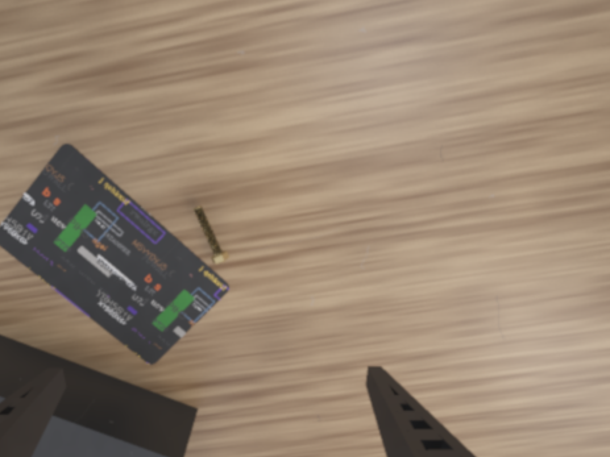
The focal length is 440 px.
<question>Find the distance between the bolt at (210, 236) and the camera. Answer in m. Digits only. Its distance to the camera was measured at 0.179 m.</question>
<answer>0.179</answer>
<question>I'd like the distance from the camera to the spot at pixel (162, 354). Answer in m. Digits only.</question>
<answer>0.195</answer>
